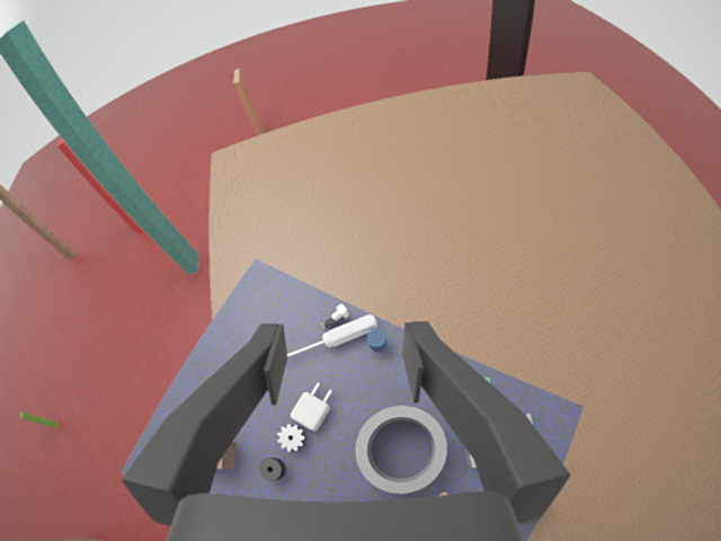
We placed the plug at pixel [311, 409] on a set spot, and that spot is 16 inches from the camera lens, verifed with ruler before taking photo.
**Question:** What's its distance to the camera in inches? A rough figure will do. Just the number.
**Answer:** 16

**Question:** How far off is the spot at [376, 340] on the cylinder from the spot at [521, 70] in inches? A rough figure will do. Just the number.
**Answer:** 69

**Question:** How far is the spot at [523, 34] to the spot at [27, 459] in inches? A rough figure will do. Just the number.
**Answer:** 151

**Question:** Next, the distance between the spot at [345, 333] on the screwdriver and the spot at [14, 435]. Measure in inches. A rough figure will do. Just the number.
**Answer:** 109

